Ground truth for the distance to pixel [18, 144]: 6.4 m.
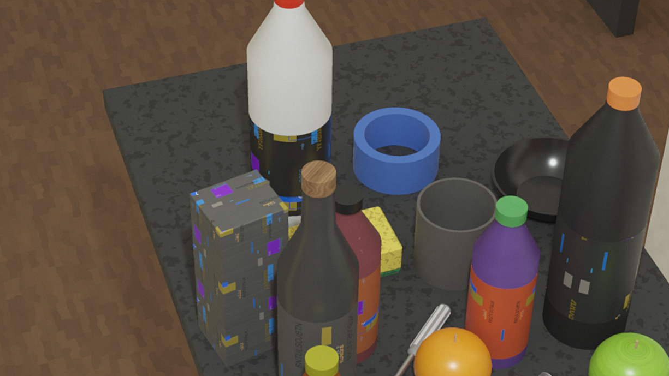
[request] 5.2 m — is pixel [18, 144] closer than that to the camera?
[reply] no
